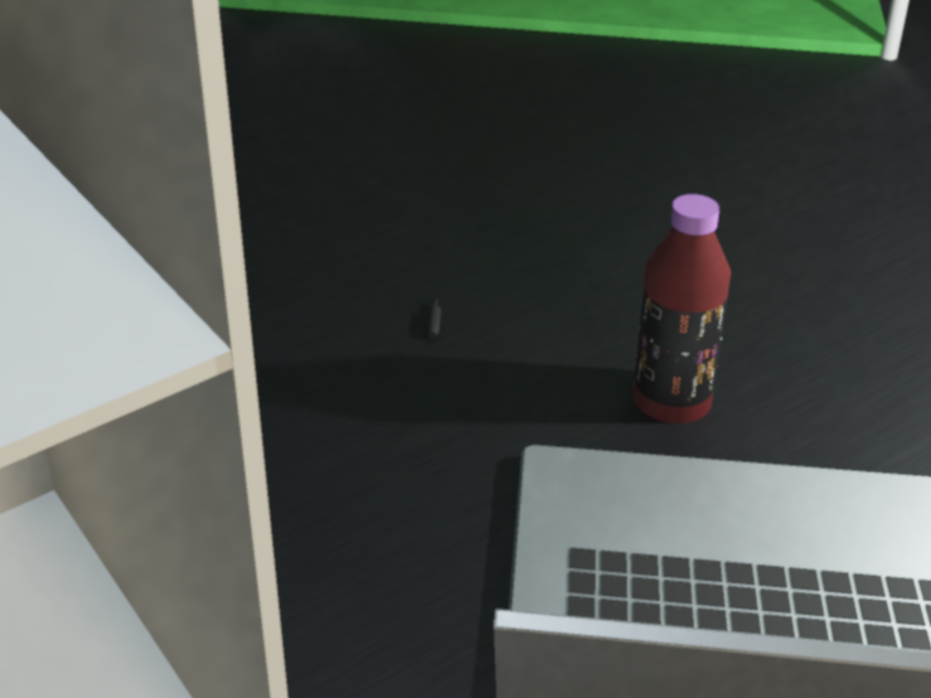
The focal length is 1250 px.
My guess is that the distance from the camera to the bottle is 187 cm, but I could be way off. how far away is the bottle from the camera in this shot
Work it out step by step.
Actual span ≈ 5.5 cm
Edge pixels: (642, 303), (723, 314)
Span in pixels = √((723 - 642)² + (314 - 303)²) = 82 px
Distance = focal length × actual span / span in pixels = 1250 × 5.5 / 82 = 83.8 cm
